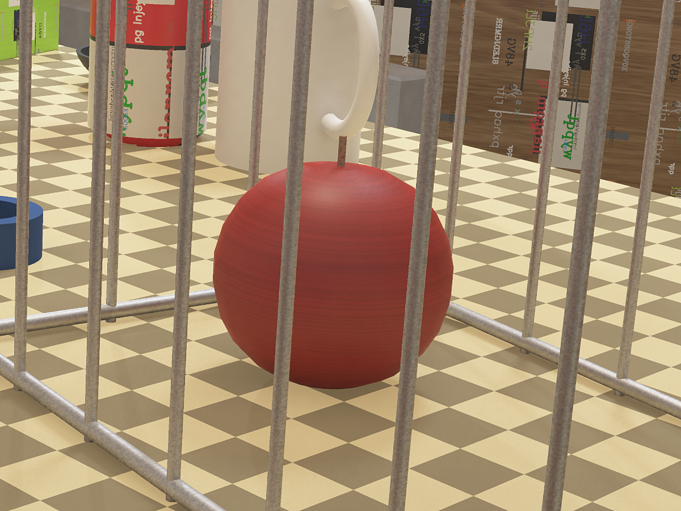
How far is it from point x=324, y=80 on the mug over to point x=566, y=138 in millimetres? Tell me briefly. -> I'd say 2374 mm.
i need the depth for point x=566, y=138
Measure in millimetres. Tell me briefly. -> Looks like 3146 mm.
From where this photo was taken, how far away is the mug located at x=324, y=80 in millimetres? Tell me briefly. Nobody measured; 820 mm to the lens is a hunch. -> Around 819 mm.
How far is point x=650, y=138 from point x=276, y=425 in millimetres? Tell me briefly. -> Looks like 191 mm.
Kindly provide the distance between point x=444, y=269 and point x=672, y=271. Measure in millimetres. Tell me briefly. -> The distance is about 217 mm.
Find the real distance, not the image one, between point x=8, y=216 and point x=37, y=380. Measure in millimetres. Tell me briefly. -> 175 mm
